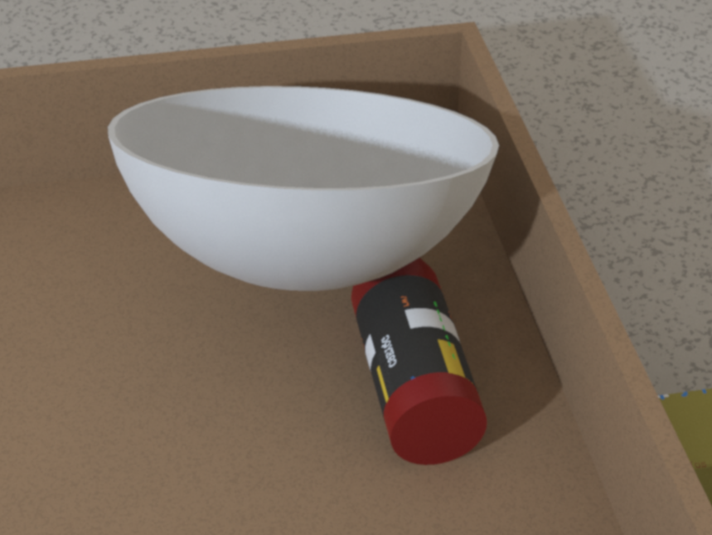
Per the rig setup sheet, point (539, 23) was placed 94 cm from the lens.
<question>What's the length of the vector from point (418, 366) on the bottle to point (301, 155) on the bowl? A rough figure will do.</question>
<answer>around 16 cm</answer>
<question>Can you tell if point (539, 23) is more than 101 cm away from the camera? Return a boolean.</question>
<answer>false</answer>
